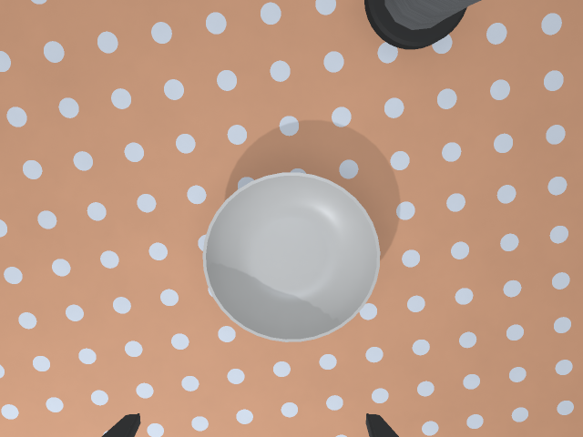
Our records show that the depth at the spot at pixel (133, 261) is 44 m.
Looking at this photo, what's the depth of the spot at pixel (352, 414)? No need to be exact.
Looks like 48cm.
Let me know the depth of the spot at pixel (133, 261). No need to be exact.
It looks closer to 44cm, so I'd double-check that 44 m.
